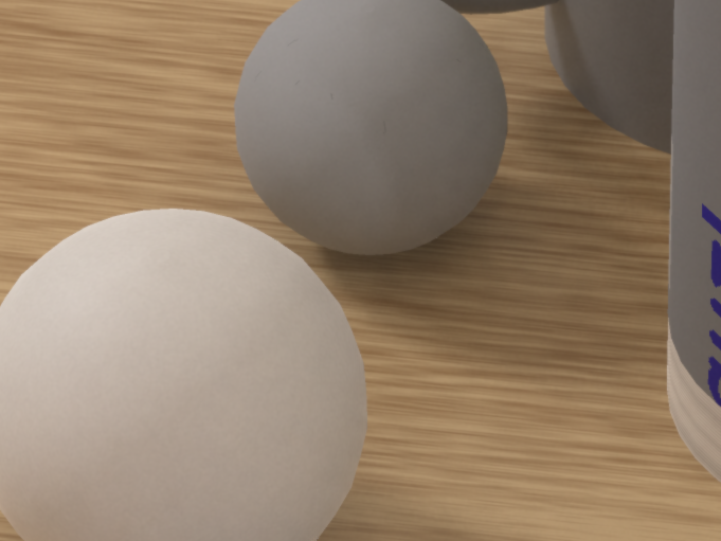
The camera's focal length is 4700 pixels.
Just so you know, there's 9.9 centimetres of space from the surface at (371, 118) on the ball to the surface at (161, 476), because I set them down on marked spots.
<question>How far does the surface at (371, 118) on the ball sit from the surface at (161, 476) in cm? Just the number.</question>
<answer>9.9</answer>
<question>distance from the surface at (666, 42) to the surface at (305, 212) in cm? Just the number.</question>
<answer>7.5</answer>
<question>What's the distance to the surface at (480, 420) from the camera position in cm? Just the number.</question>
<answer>79.5</answer>
